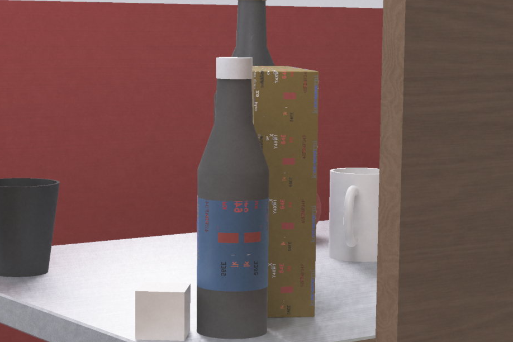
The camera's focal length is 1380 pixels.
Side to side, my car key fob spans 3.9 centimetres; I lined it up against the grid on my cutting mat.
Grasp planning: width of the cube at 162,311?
Roughly 4.7 centimetres.
